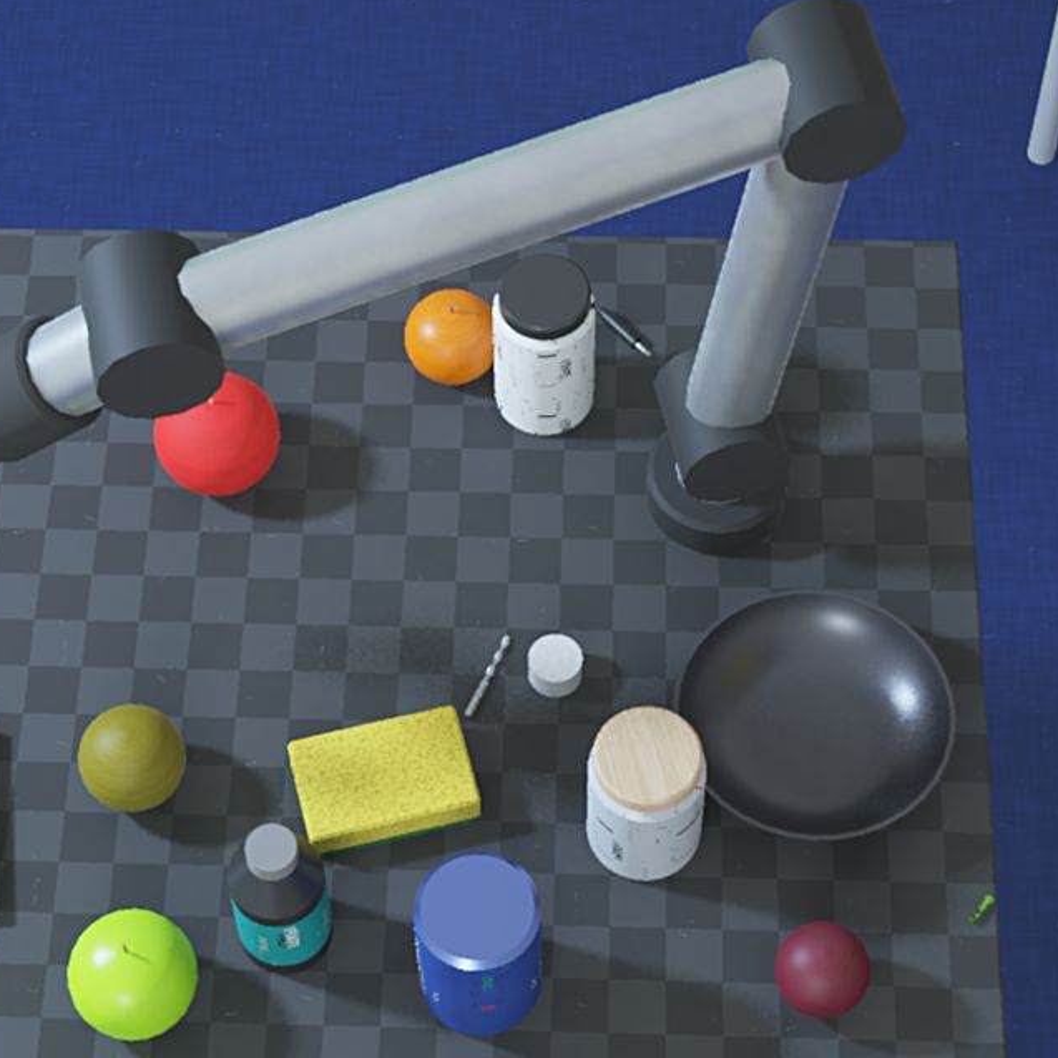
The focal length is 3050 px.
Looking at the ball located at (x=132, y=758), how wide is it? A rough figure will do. 6 centimetres
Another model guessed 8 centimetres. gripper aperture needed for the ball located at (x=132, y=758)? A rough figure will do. 6 centimetres
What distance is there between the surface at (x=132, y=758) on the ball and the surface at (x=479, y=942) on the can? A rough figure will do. 26 centimetres
